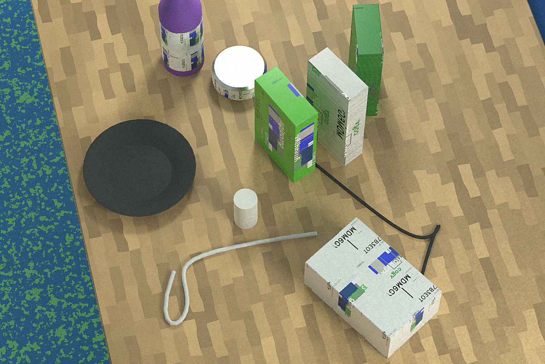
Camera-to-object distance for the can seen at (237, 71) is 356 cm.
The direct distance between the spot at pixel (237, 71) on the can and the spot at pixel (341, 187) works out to 33 cm.
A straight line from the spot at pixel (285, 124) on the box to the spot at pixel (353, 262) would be 30 cm long.
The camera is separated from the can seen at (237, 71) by 356 cm.
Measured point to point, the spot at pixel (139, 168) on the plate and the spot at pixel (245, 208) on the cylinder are 26 cm apart.
